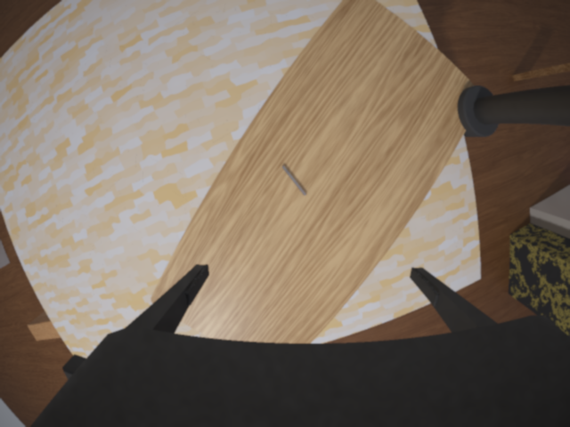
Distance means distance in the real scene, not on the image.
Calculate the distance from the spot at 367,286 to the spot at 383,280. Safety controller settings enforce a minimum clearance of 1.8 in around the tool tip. The distance is about 1.2 in.
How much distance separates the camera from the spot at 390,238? Roughly 16.8 in from the viewpoint.
